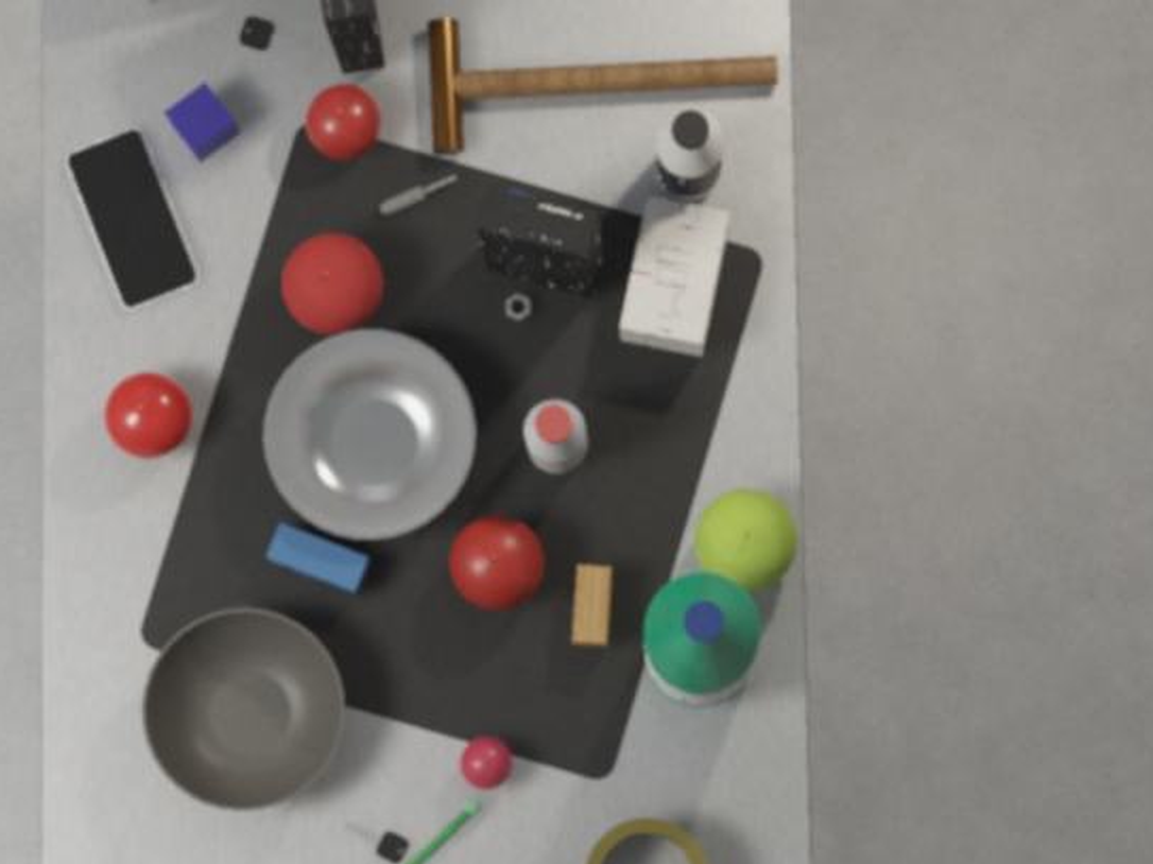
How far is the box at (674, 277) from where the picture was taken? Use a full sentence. The distance between the lens and the box at (674, 277) is 2.94 m.
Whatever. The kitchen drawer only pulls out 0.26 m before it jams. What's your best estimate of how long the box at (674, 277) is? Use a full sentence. Along its longest axis, the box at (674, 277) measures 0.12 m.
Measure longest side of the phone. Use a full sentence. The longest visible dimension of the phone is 0.14 m.
